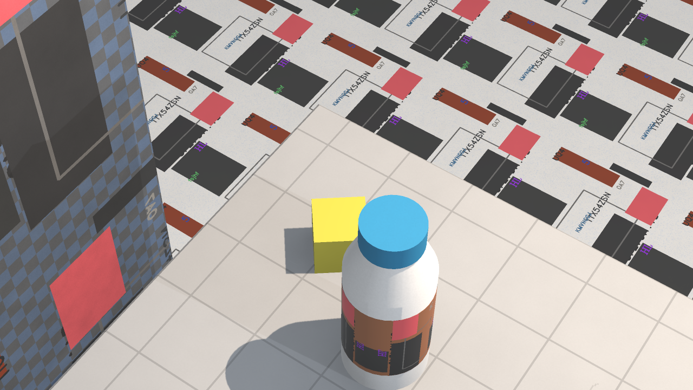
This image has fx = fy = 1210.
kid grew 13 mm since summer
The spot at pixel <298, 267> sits 632 mm from the camera.
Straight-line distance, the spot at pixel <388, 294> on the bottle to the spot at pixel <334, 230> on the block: 94 mm.
